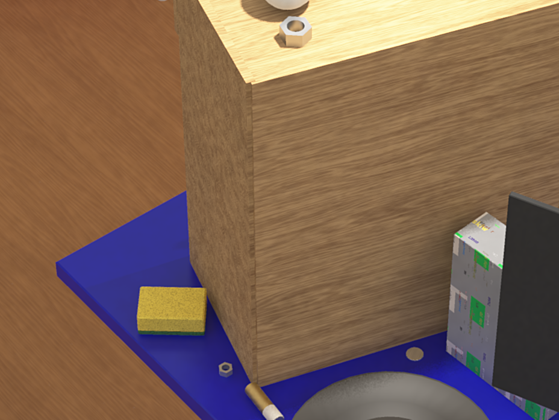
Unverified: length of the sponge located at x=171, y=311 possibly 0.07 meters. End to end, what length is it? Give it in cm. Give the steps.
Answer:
Distance: about 287.8 cm
Endpoints: (138, 310), (206, 311)
Size in pixels = sqrt((206 - 138)^2 + (311 - 310)^2) = 68 px
Focal length: about 2250 px
Actual size = distance * size in pixels / focal length = 287.8 * 68 / 2250 = 8.7 cm
